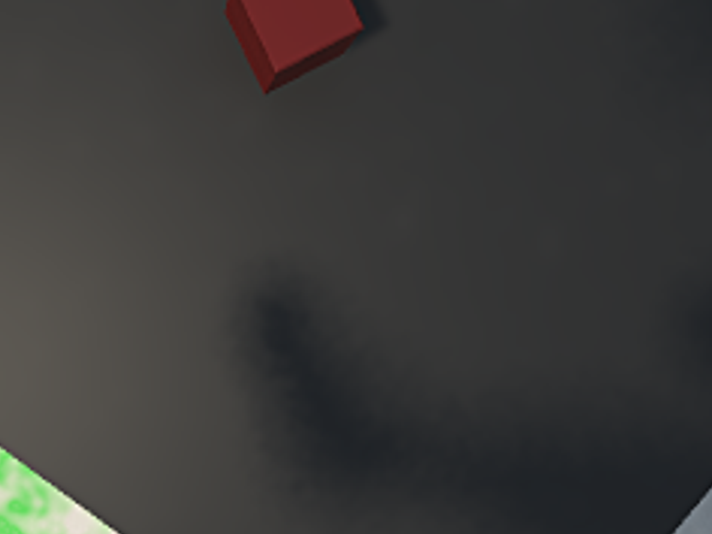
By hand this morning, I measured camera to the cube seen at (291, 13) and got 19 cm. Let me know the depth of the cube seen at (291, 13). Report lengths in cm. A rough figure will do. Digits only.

19

